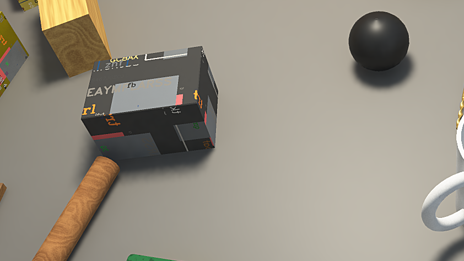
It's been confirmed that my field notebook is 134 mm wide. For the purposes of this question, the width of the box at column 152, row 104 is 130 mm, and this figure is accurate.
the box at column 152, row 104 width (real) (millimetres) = 130
